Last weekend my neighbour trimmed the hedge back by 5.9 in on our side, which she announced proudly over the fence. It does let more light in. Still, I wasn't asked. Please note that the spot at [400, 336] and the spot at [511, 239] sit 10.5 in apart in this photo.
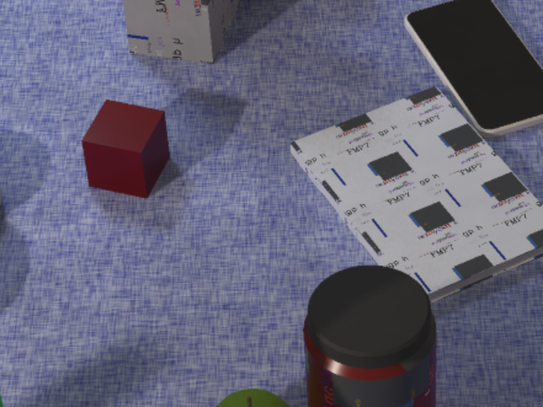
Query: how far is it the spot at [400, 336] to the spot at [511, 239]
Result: 10.5 in
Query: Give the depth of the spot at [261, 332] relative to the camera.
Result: about 55.2 in
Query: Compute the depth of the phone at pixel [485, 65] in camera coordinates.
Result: about 62.2 in
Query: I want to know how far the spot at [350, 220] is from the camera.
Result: about 57.5 in
